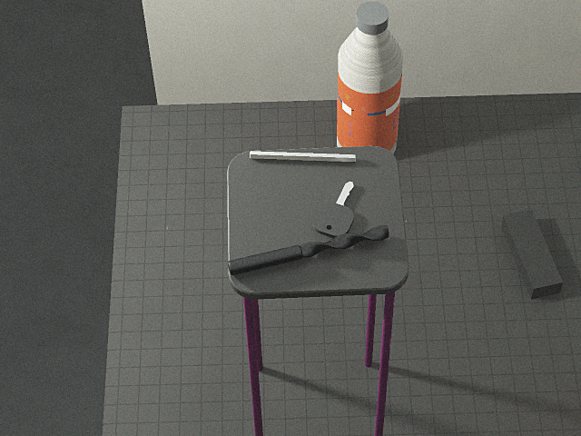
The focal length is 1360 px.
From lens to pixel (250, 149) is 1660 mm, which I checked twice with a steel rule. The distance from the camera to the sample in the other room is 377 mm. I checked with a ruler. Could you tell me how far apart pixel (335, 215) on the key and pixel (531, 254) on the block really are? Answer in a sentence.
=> Going straight from pixel (335, 215) on the key to pixel (531, 254) on the block covers 459 mm.
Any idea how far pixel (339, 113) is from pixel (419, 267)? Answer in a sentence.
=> The direct distance between pixel (339, 113) and pixel (419, 267) works out to 204 mm.
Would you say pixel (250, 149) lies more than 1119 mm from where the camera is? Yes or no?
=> yes
